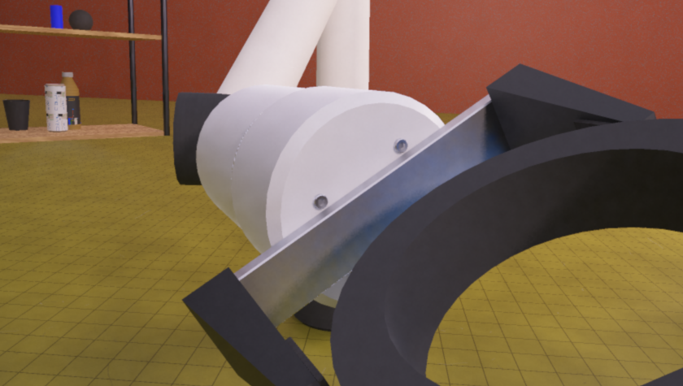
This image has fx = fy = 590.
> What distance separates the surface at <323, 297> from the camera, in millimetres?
200 millimeters
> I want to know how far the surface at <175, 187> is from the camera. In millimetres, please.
1054 millimeters
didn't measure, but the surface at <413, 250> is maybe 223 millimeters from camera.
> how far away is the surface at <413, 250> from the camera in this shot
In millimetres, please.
149 millimeters
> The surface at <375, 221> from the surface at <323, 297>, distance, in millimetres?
32 millimeters
